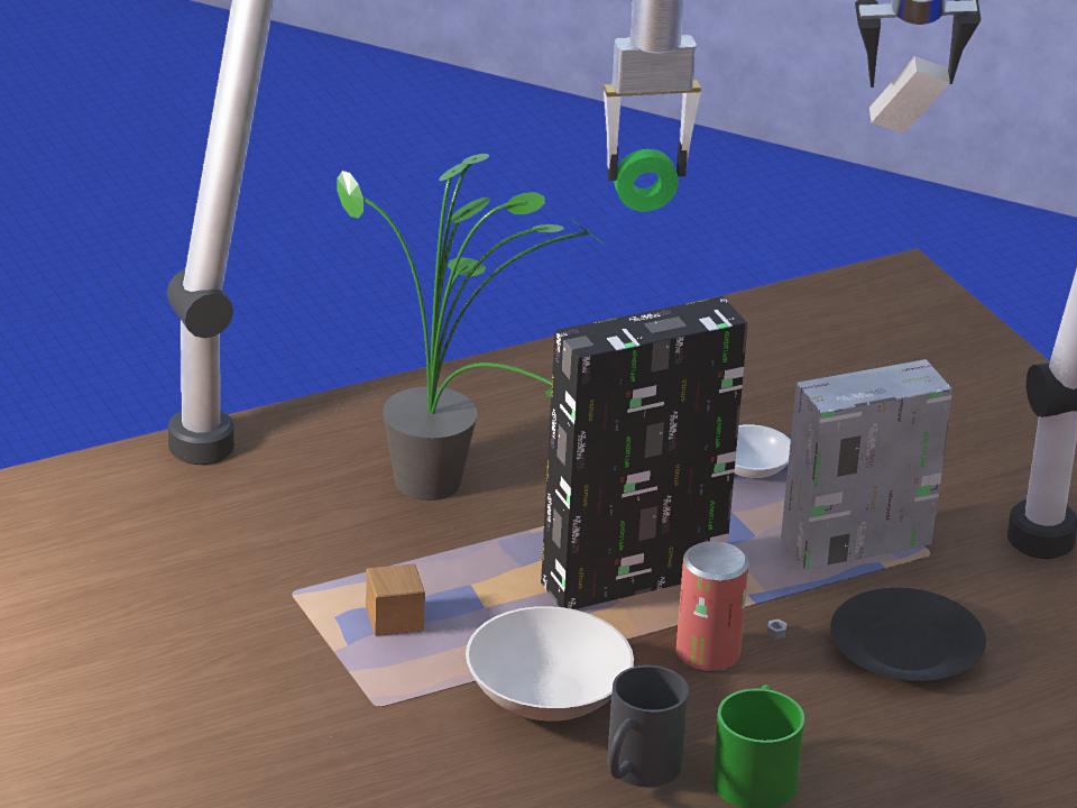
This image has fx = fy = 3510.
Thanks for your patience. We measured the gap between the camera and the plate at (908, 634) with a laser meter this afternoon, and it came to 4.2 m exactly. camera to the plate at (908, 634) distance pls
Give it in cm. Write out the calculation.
Depth = 420.0 cm (your figure)
No estimate is needed, so the answer is 420.0 cm.
